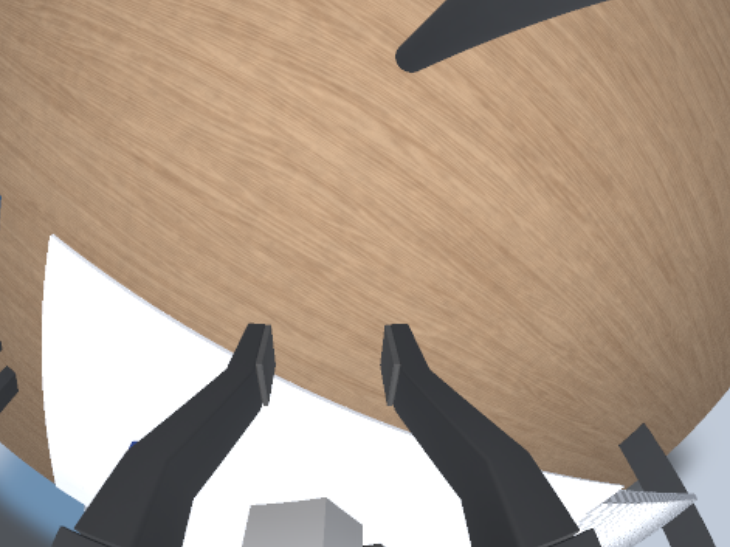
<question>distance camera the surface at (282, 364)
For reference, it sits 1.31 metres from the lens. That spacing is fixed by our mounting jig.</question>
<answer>That's 1.31 metres.</answer>
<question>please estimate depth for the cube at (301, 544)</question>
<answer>The camera is 0.14 metres from the cube at (301, 544).</answer>
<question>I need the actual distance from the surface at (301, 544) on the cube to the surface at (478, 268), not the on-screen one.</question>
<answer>I get 1.111 metres.</answer>
